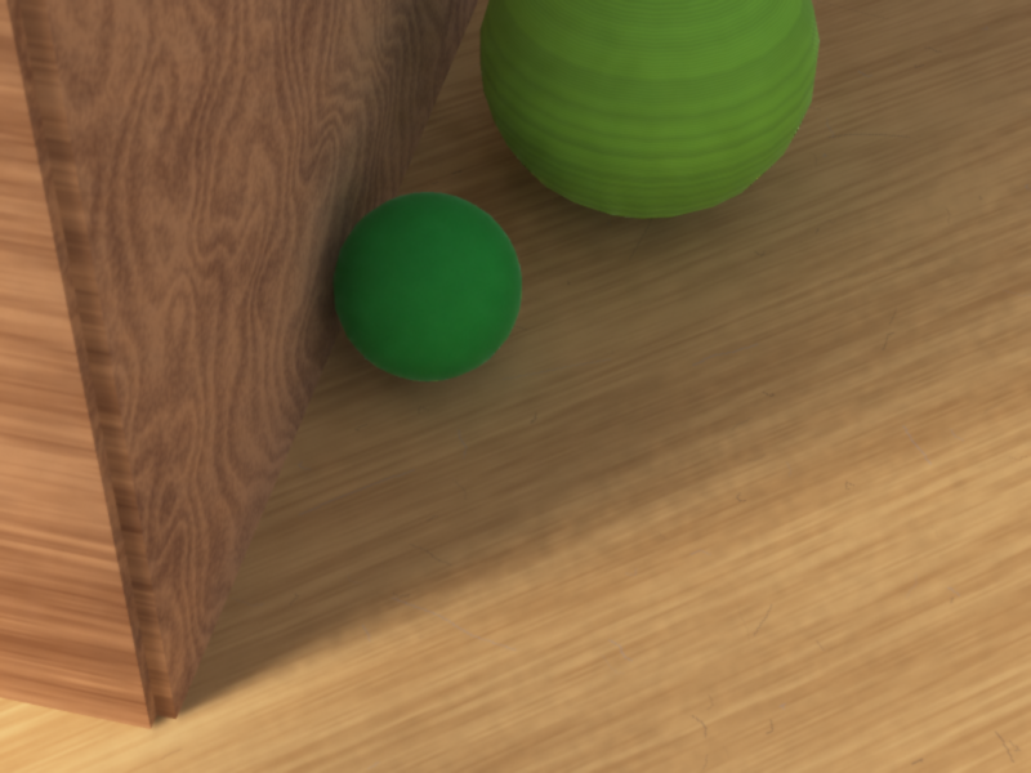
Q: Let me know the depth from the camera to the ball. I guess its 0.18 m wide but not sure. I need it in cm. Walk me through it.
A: Actual span: about 4.2 cm
Edge pixels: (334, 286), (521, 286)
Span in the image = 521 - 334 = 187 px
Focal length: about 2200 px
Distance = focal length * actual span / span in the image = 2200 * 4.2 / 187 = 49.4 cm
